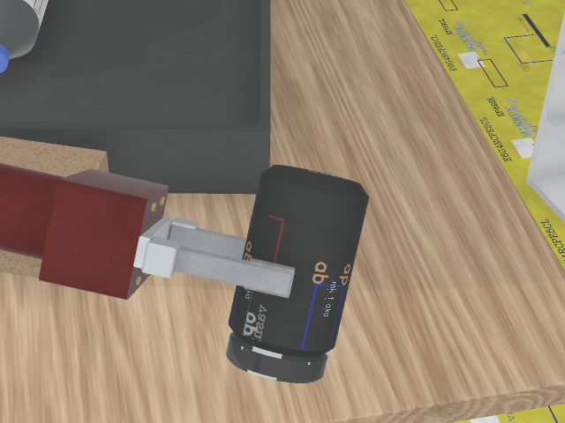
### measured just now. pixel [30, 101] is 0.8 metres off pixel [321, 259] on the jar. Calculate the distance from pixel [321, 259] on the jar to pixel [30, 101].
0.8 metres

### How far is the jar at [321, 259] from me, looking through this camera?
around 0.736 metres

